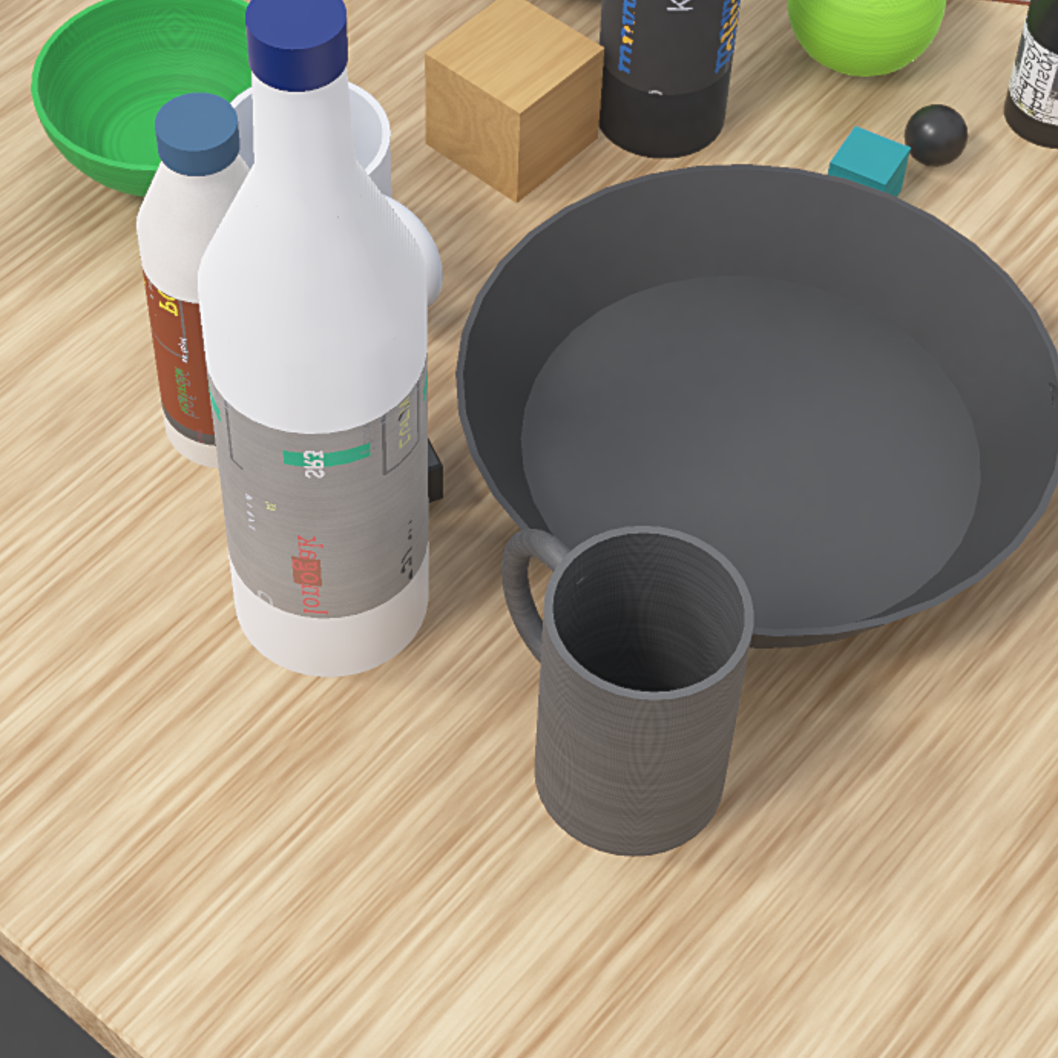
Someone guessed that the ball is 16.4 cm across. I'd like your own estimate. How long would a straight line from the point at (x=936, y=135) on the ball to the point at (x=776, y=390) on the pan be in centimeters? Roughly 15.3 cm in a straight line.
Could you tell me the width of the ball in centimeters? Looks like 2.7 cm.
